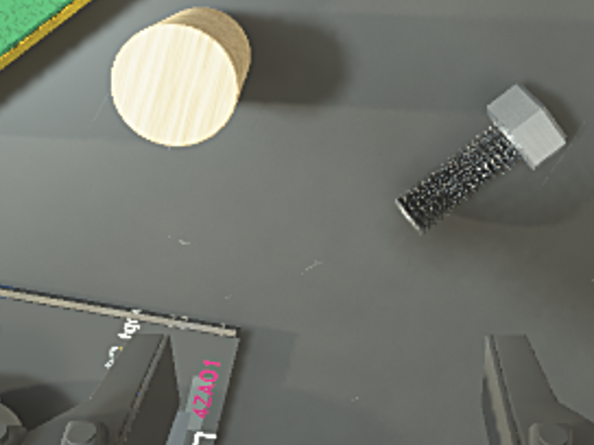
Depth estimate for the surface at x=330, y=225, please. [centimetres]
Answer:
Approximately 30.2 cm
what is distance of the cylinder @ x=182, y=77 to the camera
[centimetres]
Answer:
Approximately 20.4 cm
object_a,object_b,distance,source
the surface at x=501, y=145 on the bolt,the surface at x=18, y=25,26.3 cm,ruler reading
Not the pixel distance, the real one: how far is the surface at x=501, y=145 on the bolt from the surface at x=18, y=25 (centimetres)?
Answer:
26.3 cm
